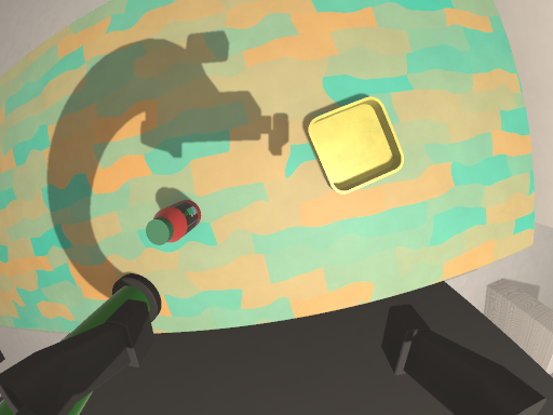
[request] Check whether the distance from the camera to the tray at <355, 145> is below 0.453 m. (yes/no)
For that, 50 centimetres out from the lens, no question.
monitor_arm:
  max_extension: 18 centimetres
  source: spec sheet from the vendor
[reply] No.
